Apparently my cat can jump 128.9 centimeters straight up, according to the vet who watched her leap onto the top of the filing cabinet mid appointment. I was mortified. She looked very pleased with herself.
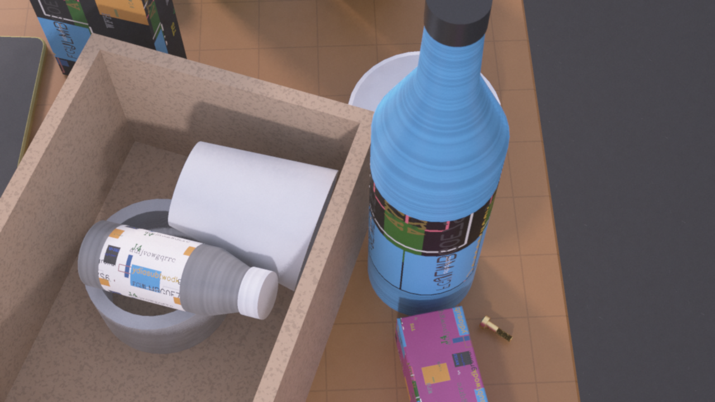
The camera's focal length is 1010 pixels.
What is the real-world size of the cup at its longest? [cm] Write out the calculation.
Depth: about 62.1 cm
Edge pixels: (179, 178), (318, 231)
Size in the image = sqrt((318 - 179)^2 + (231 - 178)^2) = 149 px
Actual size = depth * size in the image / focal length = 62.1 * 149 / 1010 = 9.2 cm
